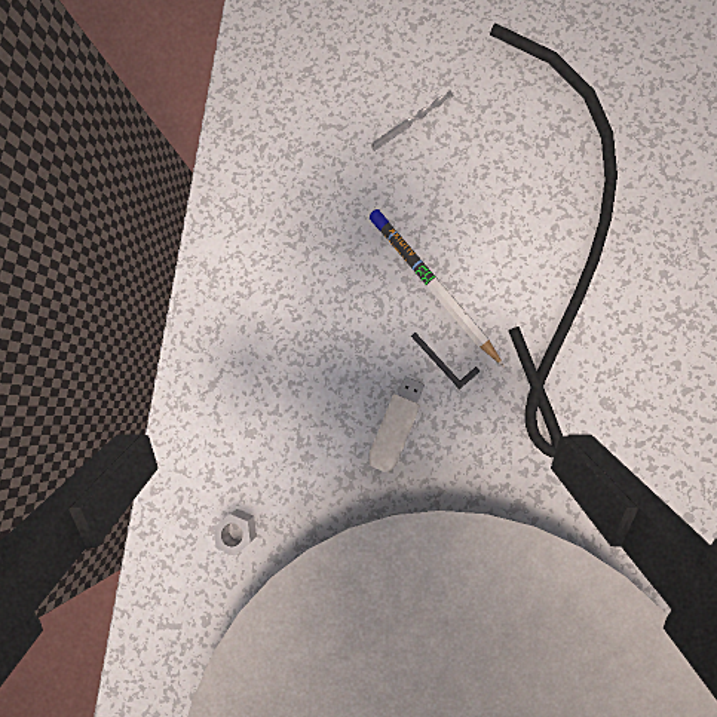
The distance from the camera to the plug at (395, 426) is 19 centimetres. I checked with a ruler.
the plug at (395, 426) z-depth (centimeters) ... 19
